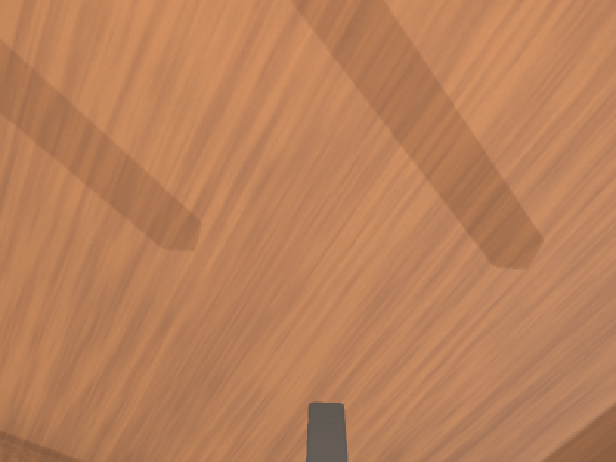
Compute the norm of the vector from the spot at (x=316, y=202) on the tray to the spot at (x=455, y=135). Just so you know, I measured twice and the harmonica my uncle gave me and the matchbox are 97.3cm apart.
3.4cm
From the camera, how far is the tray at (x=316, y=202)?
11.1cm
